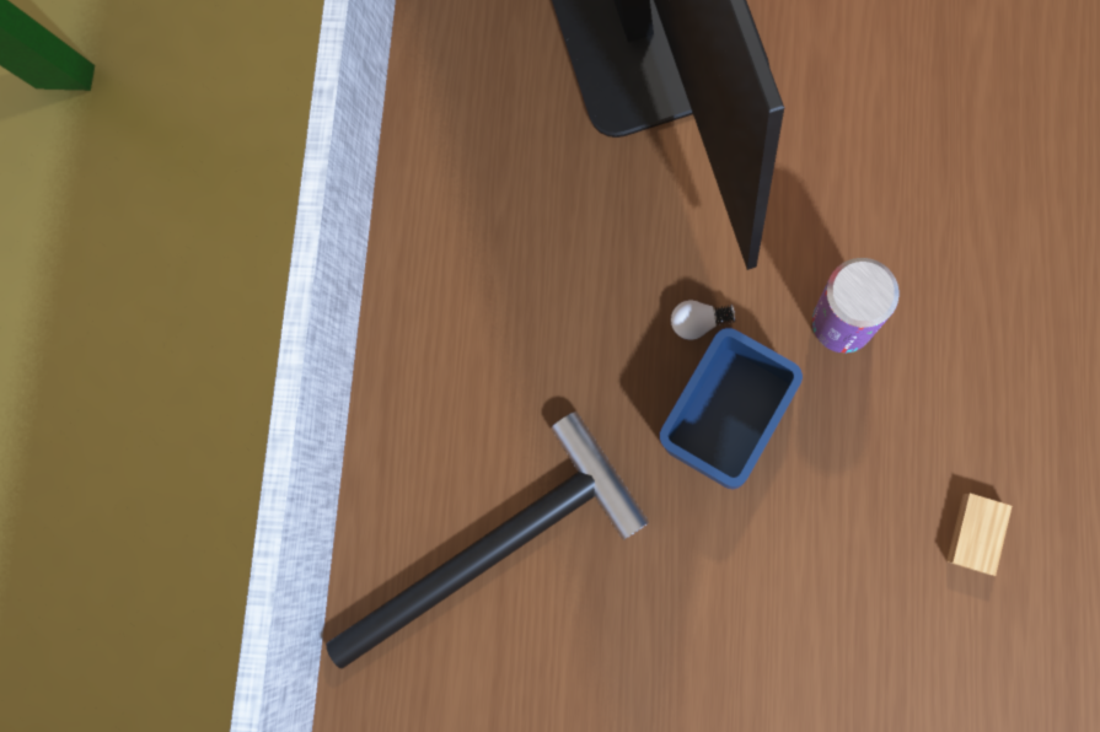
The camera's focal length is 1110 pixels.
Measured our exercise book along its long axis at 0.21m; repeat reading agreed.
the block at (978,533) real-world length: 0.055m
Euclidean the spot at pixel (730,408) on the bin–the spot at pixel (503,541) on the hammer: 0.219m
